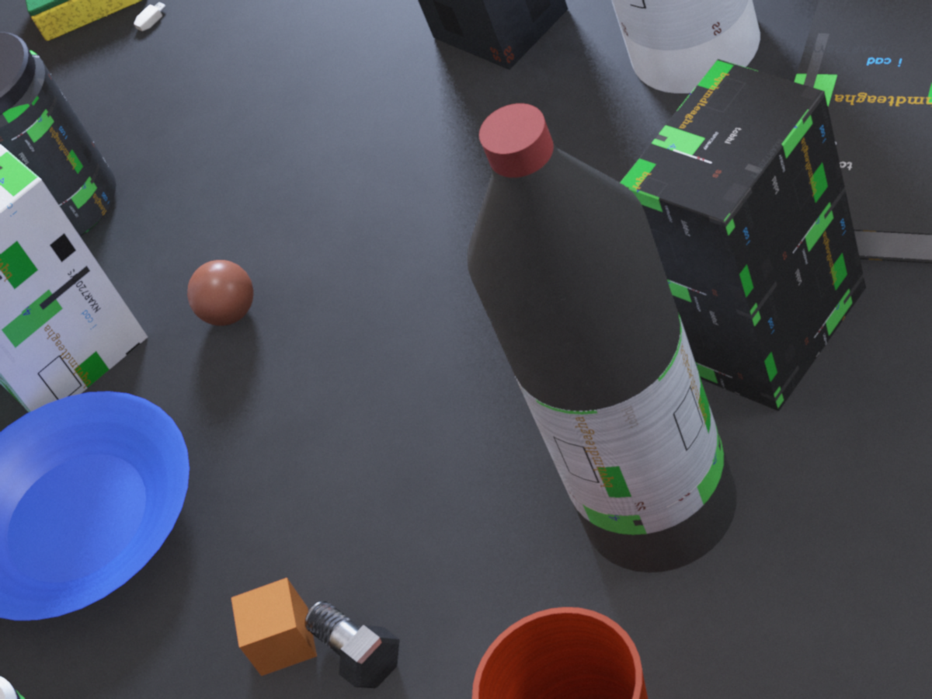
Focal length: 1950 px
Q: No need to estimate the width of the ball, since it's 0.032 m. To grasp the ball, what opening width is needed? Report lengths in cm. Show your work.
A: Actual span ≈ 3.2 cm (your figure)
Answer: 3.2 cm
